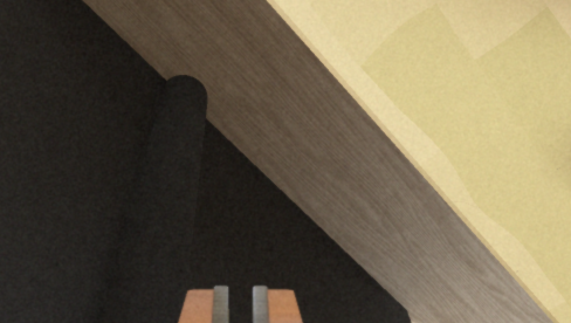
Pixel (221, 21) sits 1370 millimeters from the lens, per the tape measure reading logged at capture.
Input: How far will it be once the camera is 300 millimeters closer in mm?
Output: 1070 millimeters
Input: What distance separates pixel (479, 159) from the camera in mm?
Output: ~280 millimeters
